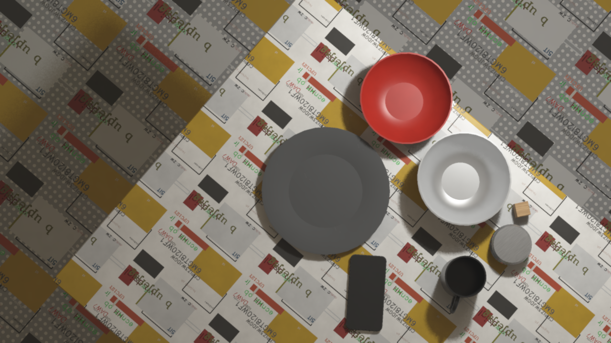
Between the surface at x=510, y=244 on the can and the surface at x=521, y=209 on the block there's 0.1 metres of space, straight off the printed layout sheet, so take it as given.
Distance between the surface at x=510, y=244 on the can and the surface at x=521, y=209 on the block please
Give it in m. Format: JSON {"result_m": 0.1}
